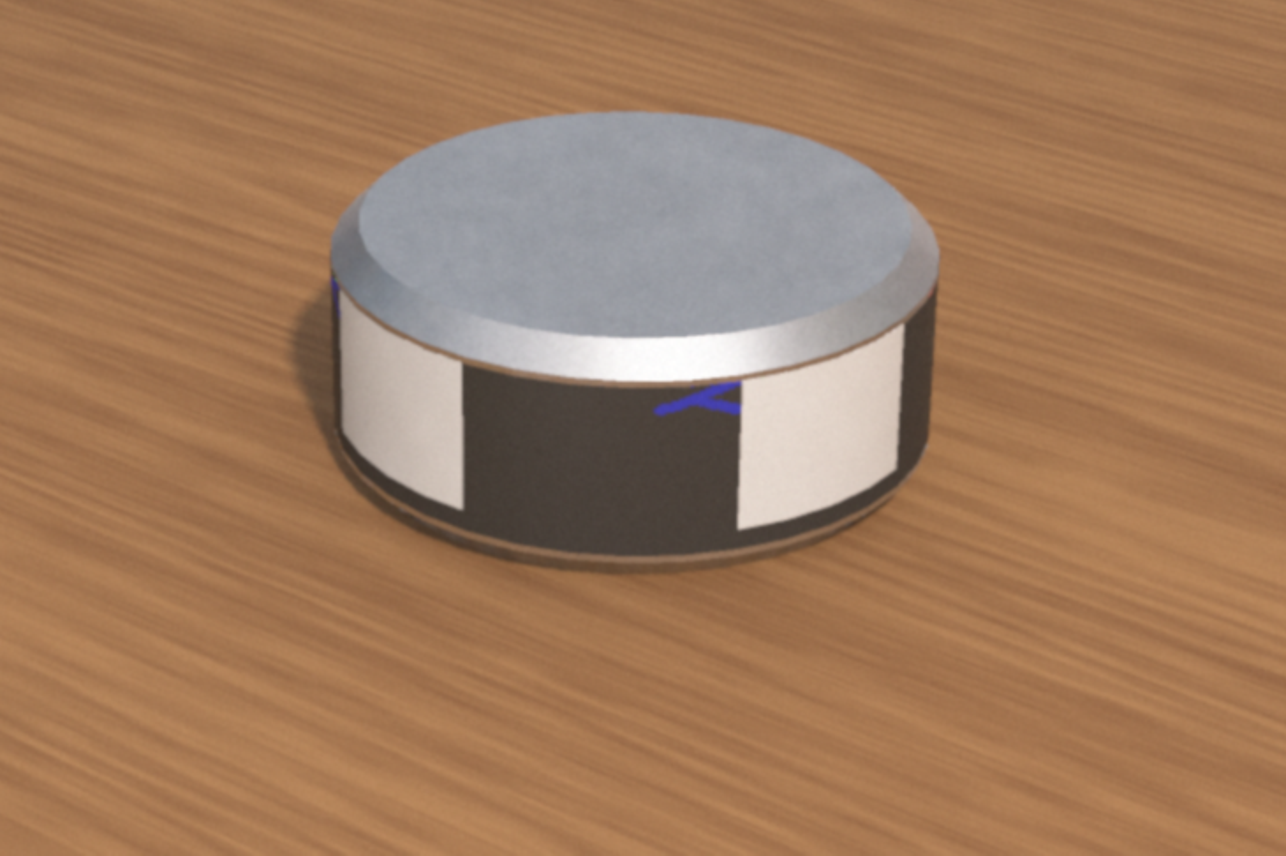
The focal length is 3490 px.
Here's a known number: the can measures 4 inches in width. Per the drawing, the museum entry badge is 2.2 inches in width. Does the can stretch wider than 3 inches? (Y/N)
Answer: Y
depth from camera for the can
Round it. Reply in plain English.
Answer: The distance from the camera to the can is 22 inches.
